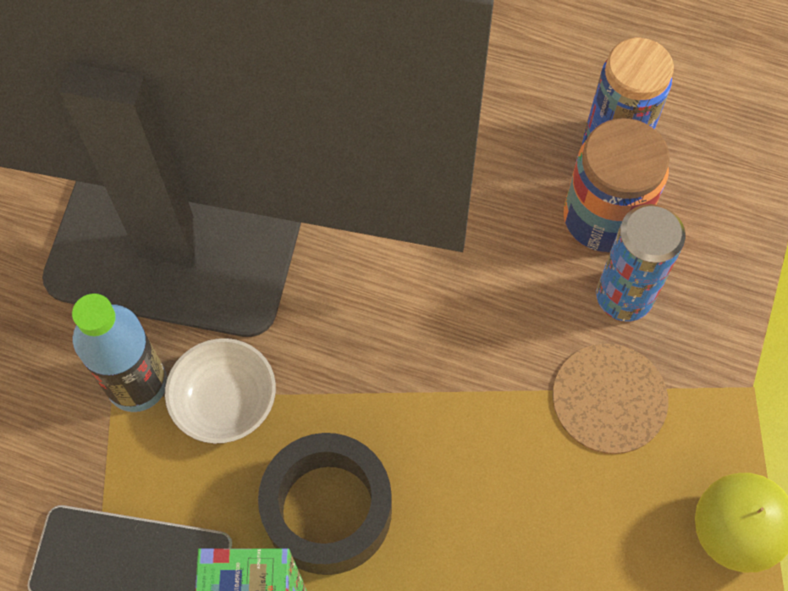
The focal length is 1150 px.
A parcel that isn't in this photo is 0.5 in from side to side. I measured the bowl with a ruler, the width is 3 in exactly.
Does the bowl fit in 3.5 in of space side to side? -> Yep.
